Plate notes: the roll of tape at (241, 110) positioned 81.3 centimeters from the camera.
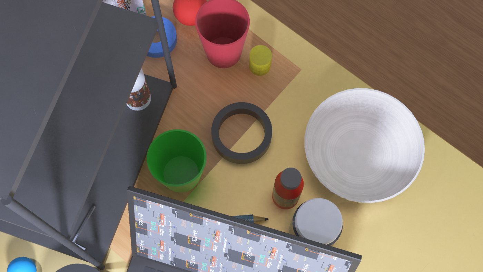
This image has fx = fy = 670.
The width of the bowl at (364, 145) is 13.8 centimeters.
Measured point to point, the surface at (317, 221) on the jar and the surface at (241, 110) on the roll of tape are 17.8 centimeters apart.
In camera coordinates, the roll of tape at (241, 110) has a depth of 81.3 centimeters.
